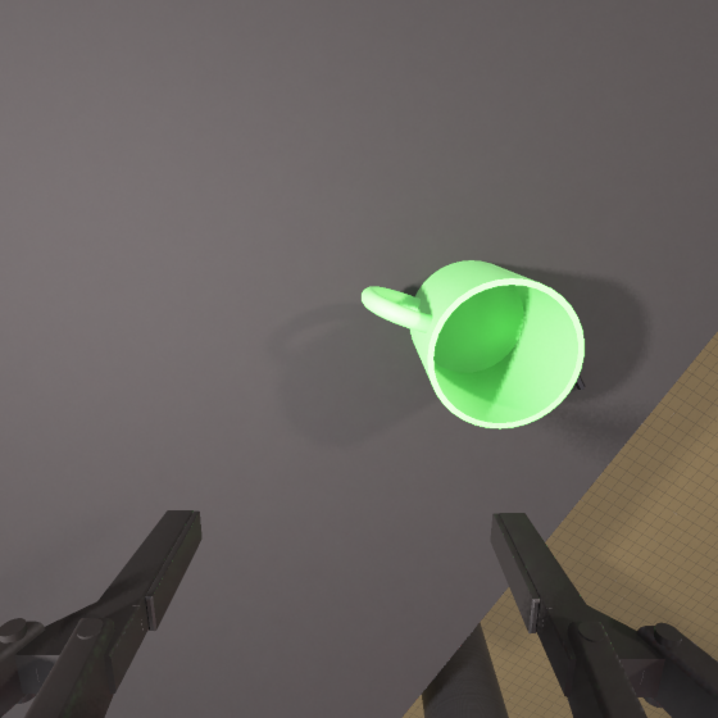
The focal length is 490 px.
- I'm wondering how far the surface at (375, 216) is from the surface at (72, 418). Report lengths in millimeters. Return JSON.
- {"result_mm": 253}
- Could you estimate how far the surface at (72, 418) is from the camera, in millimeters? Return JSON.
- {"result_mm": 348}
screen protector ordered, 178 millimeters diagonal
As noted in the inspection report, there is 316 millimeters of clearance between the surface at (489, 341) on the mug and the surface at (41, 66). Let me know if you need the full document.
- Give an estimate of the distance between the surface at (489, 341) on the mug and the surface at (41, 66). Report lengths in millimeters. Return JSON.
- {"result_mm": 316}
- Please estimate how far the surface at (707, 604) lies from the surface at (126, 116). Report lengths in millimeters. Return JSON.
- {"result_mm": 1713}
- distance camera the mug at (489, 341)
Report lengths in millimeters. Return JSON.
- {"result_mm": 330}
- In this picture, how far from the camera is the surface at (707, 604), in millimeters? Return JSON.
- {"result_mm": 1340}
